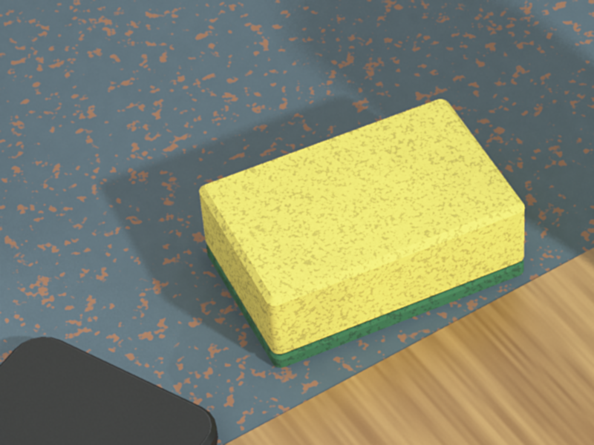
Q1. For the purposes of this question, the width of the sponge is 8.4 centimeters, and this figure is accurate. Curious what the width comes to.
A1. 8.4 centimeters

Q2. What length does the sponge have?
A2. 12.6 centimeters

